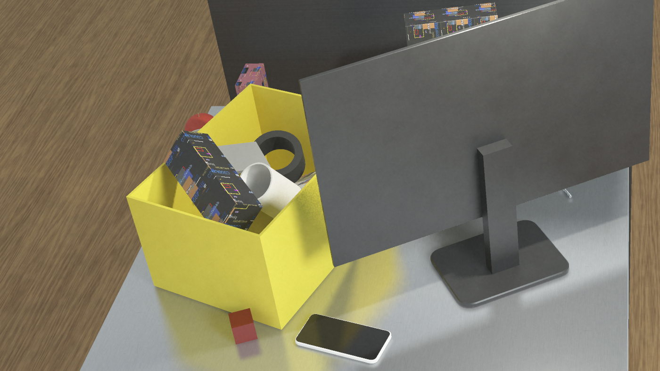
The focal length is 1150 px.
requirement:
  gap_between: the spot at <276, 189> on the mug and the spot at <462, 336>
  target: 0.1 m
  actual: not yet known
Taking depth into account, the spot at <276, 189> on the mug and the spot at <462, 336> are 0.42 m apart.
